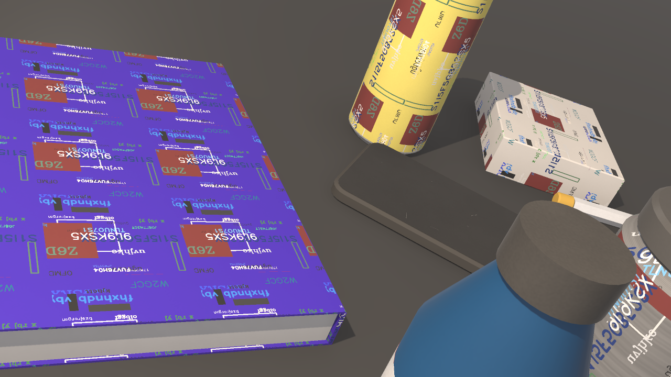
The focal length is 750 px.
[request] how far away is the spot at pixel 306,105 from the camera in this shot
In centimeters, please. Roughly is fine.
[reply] It's roughly 49cm from the lens.
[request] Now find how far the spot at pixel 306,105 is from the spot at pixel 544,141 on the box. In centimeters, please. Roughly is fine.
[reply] Somewhere around 16cm.
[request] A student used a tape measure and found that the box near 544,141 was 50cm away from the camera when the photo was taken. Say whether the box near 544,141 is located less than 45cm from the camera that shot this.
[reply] no
